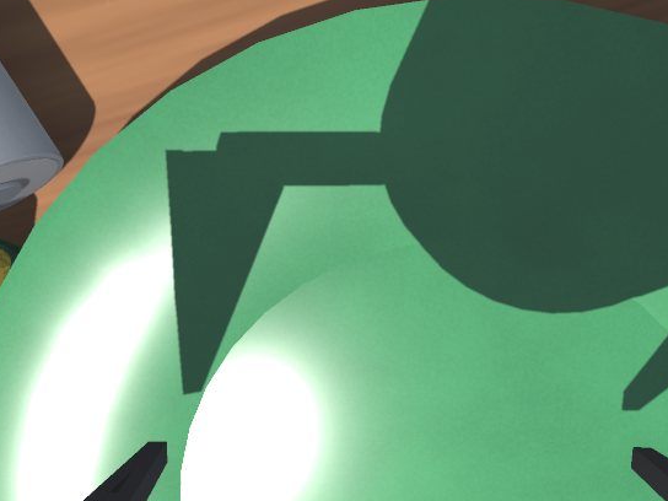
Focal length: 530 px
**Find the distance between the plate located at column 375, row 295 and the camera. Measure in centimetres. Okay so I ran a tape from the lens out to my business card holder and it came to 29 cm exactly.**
13.1

